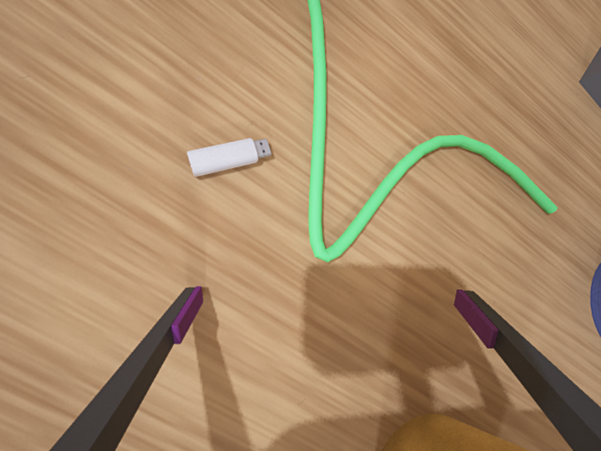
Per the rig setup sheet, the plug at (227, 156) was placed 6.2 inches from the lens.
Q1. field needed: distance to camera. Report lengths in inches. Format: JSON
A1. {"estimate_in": 6.2}

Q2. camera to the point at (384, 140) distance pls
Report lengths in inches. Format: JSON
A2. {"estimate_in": 7.7}

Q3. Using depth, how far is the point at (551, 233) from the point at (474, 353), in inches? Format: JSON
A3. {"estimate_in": 4.3}

